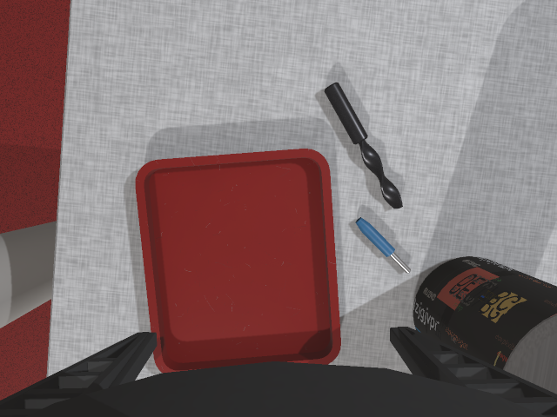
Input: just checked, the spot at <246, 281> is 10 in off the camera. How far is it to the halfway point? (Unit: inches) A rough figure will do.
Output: 5 in
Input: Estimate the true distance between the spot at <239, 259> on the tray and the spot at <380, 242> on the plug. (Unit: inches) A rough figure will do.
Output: approx. 3 in
